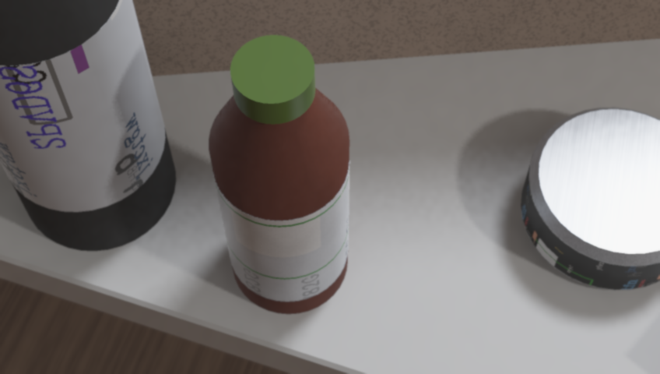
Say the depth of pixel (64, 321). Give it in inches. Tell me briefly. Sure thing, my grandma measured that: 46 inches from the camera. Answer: The distance between the lens and pixel (64, 321) is 46 inches.
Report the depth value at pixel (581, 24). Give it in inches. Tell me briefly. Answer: The depth of pixel (581, 24) is 21.9 inches.
